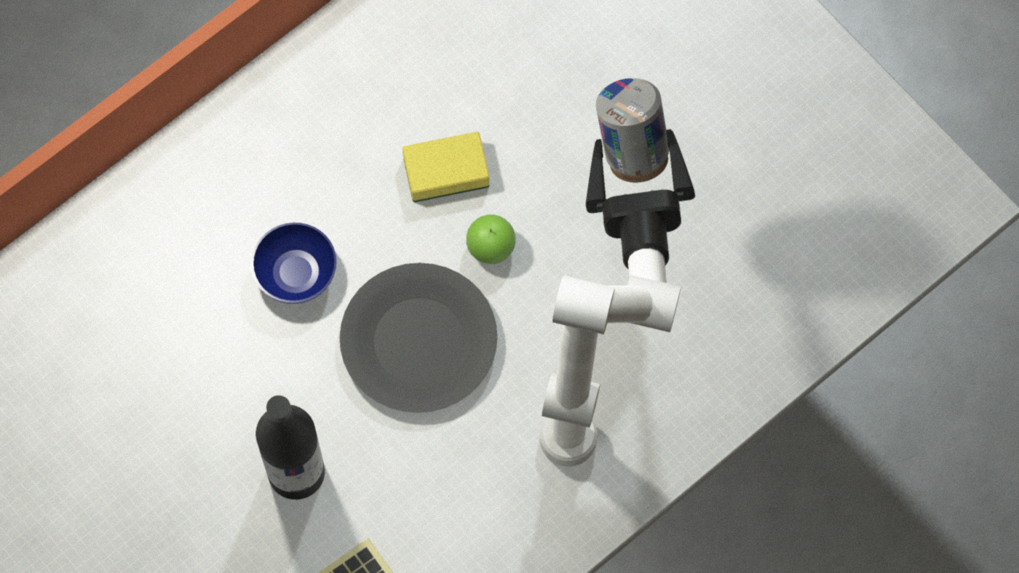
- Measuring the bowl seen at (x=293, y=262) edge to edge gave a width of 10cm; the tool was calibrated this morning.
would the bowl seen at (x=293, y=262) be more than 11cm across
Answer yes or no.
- No.
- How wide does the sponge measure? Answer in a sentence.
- For the sponge, the width is 10cm.
